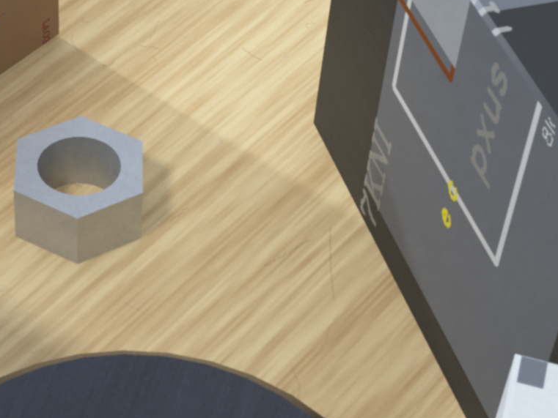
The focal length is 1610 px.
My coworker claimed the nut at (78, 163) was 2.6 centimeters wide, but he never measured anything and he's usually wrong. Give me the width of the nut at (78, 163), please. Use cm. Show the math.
Depth ~ 31.9 cm
Opposite edges: (14, 189), (142, 189)
Size in pixels = 142 - 14 = 128 px
Real size = depth * size in pixels / focal length = 31.9 * 128 / 1610 = 2.5 cm
